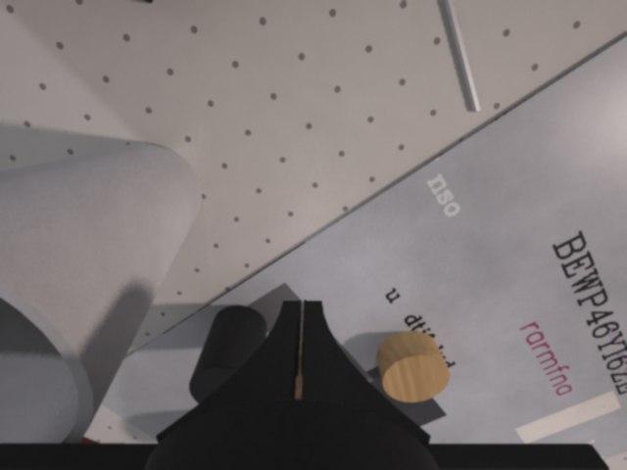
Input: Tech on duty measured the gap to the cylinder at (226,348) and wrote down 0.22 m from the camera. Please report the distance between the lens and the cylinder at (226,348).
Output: 0.22 m
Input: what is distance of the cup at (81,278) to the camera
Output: approximately 0.095 m
